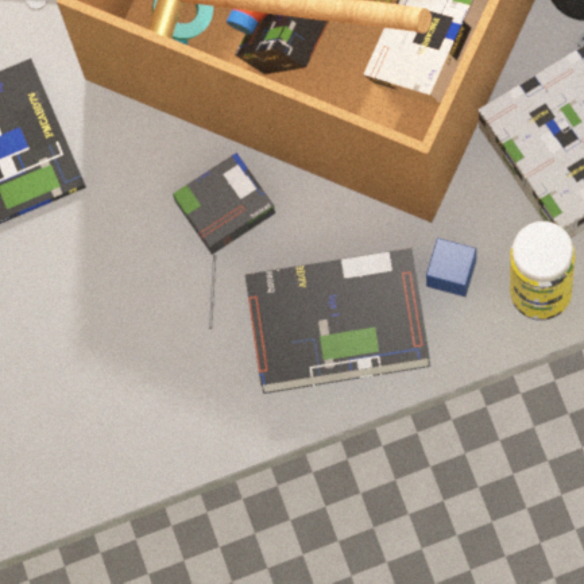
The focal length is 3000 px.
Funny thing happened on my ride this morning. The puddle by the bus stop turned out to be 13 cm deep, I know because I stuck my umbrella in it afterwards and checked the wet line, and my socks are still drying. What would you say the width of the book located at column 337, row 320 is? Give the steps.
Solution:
Depth ≈ 303.8 cm
Edge pixels: (253, 334), (421, 307)
Apparent span = sqrt((421 - 253)^2 + (334 - 307)^2) = 170 px
Actual span = depth * apparent span / focal length = 303.8 * 170 / 3000 = 17.2 cm
